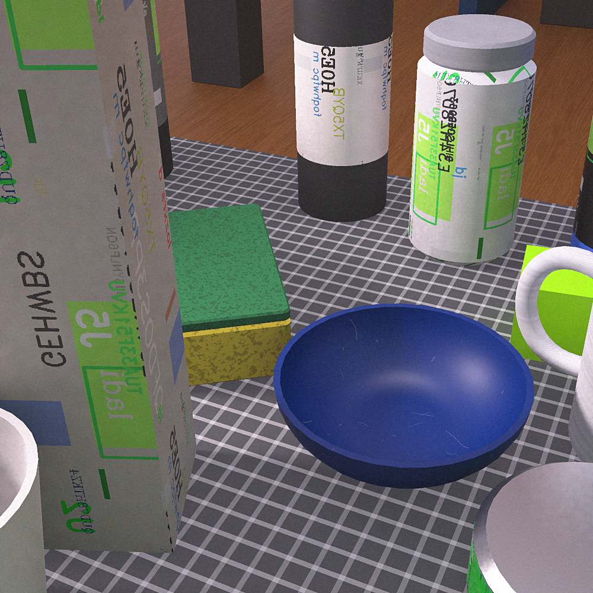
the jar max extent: 14.1 centimeters.
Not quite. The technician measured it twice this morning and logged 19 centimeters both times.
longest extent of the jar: 19 centimeters.
